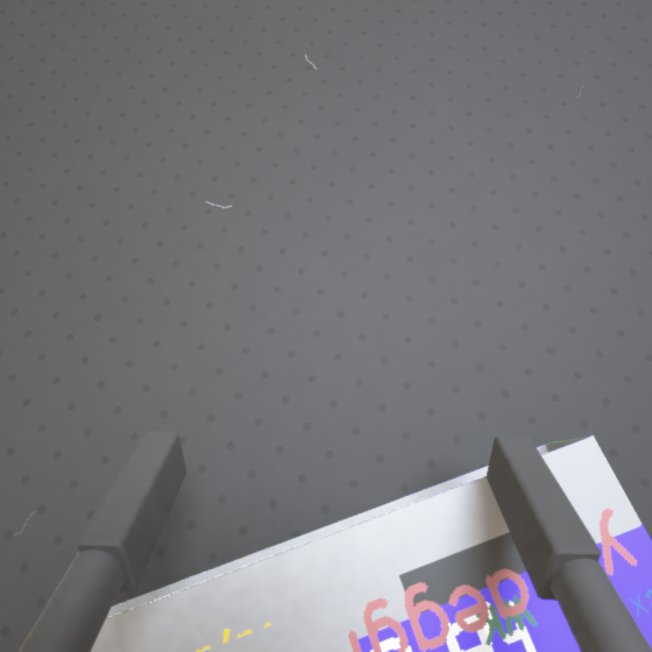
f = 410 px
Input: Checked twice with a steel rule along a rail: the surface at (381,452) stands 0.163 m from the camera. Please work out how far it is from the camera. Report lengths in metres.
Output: 0.163 m
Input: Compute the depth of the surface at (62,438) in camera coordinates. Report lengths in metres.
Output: 0.169 m
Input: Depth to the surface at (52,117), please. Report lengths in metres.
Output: 0.23 m
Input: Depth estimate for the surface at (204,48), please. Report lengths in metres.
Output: 0.244 m
